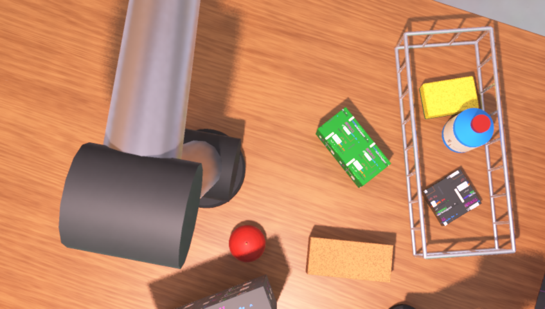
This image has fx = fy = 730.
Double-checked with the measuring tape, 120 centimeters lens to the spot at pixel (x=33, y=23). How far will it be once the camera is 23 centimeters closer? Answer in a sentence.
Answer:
That comes to 97 centimeters.
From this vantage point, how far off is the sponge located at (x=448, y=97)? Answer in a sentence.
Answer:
The sponge located at (x=448, y=97) has a depth from the camera of 114.9 centimeters.
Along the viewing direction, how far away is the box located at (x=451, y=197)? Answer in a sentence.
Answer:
The distance from the camera to the box located at (x=451, y=197) is 114.2 centimeters.
